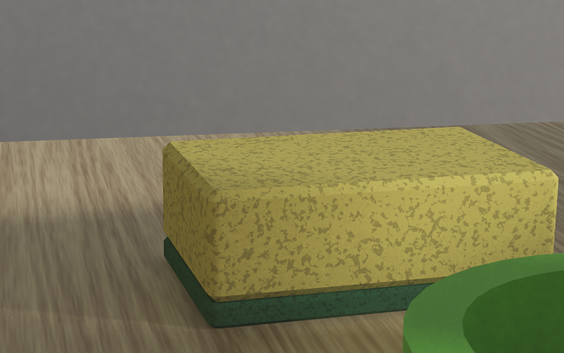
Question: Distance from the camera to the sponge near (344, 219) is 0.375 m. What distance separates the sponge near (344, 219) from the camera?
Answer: 0.375 m.

